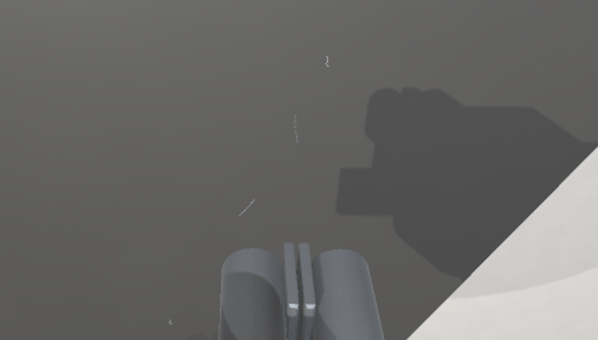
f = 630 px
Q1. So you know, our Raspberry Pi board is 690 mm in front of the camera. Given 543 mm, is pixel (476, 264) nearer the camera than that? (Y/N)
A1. Y

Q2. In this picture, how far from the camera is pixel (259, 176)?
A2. about 288 mm

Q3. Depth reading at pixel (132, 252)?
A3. about 310 mm

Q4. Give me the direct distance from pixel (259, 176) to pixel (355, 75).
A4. about 63 mm

